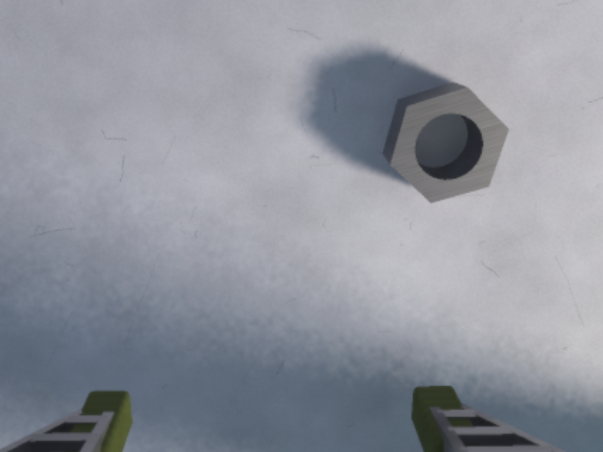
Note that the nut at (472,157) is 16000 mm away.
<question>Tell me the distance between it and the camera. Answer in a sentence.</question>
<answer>It looks closer to 231 mm, so I'd double-check that 16000 mm.</answer>
